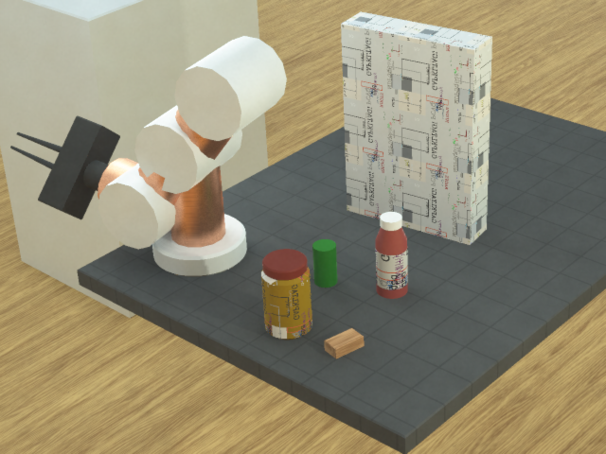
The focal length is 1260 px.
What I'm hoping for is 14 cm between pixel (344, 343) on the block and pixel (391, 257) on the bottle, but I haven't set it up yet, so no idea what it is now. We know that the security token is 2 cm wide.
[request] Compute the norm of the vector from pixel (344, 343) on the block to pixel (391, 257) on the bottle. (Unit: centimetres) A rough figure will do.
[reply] About 16 cm
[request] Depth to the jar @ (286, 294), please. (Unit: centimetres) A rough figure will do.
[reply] About 166 cm
